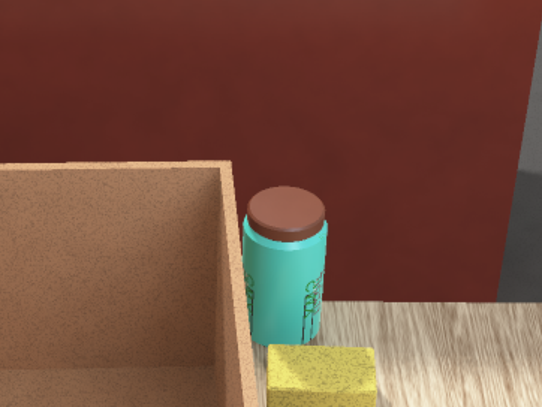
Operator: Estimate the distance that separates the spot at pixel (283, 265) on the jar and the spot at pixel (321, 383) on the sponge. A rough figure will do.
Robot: Approx. 0.1 metres
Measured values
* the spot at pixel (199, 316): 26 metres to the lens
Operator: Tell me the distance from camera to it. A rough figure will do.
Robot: I think there's been a mix-up: it looks like 1.4 metres, not 26 metres.
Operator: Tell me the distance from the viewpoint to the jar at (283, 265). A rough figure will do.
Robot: Approx. 1.4 metres
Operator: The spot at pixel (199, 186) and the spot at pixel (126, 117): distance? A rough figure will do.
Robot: Approx. 0.5 metres
